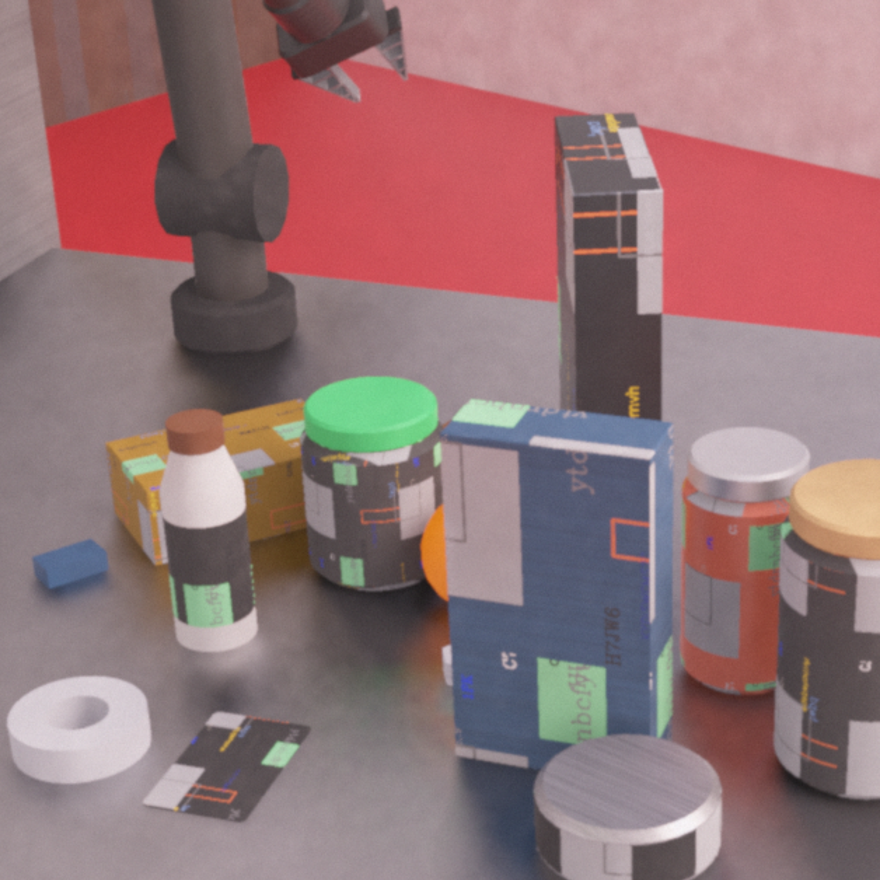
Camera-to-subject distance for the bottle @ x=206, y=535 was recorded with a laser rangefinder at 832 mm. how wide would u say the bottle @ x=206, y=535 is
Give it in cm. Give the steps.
Depth ≈ 83.2 cm (as stated)
Endpoints: (164, 534), (247, 525)
Size in pixels = √((247 - 164)² + (534 - 525)²) = 83 px
Focal length ≈ 2130 px
True size = depth · size in pixels / focal length = 83.2 · 83 / 2130 = 3.2 cm
